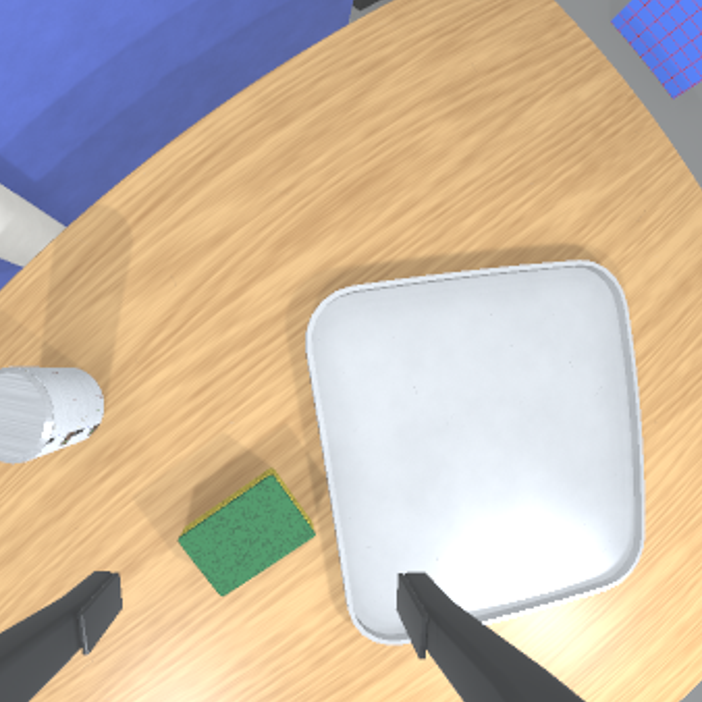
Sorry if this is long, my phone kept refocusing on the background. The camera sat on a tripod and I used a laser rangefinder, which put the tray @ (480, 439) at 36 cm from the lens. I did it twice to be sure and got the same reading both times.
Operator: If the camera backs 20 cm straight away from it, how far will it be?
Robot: 56 cm
